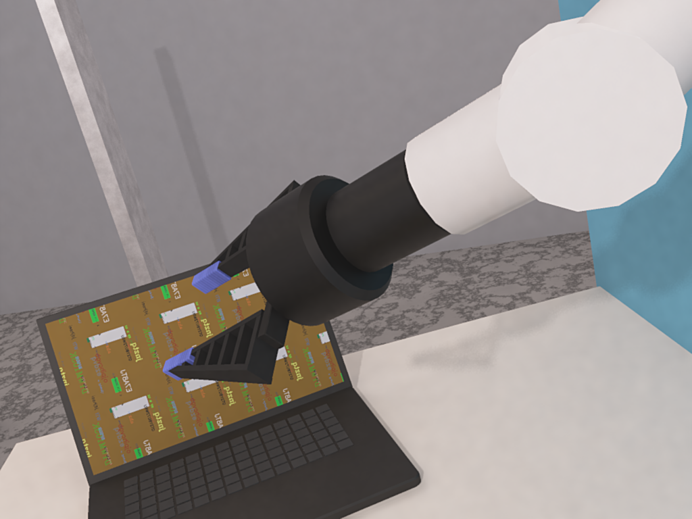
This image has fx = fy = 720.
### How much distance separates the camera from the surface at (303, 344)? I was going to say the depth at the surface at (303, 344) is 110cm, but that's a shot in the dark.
95.2cm

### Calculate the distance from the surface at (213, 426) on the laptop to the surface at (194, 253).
305.8cm

